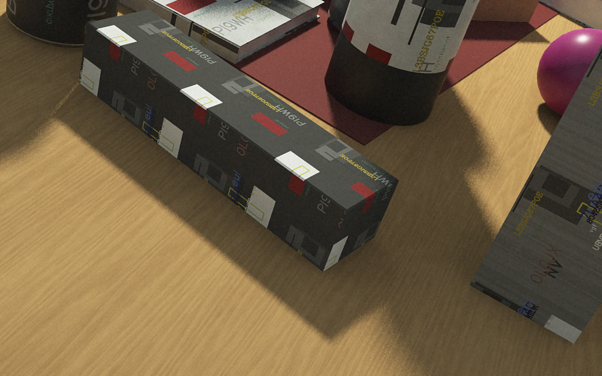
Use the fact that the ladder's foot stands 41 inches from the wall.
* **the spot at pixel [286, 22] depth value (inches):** 22
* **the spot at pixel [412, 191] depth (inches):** 18
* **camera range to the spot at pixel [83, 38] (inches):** 19
